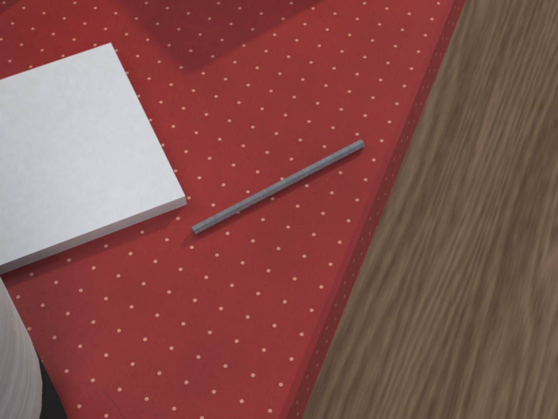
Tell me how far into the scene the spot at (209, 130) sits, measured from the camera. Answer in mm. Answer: 389
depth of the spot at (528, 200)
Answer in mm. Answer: 1262
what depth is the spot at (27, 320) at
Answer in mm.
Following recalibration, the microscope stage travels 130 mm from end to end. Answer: 345
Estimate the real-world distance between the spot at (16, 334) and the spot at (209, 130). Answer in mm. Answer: 146
